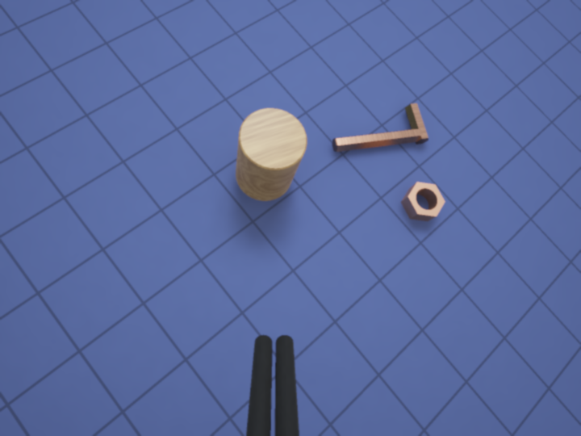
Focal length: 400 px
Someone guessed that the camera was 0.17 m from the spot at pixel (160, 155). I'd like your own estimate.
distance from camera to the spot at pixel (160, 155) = 0.181 m.
